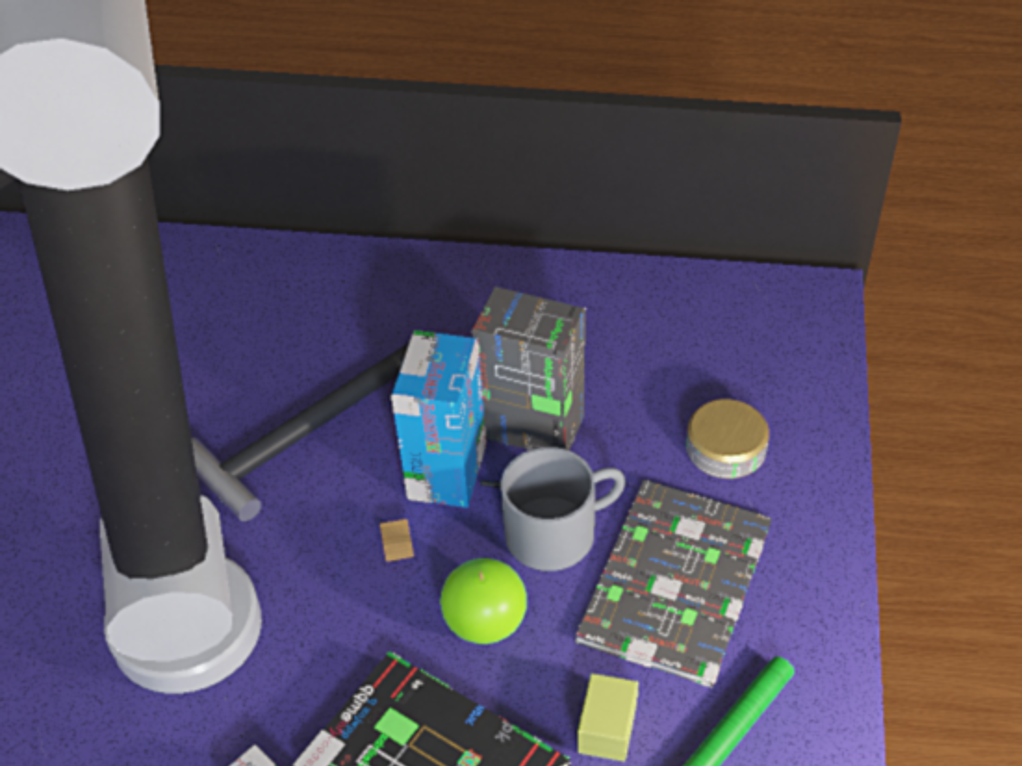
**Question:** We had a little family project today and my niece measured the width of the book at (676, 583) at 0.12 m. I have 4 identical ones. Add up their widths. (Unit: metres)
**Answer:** 0.48 m

